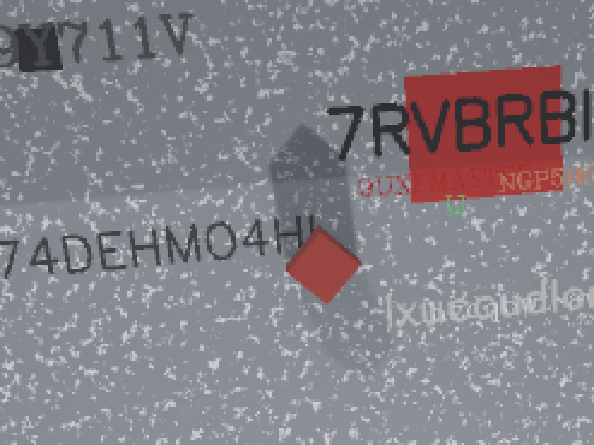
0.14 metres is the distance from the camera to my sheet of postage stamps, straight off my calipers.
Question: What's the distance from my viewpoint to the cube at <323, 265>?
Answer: Around 0.258 metres

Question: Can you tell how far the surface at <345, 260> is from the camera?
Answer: Around 0.257 metres

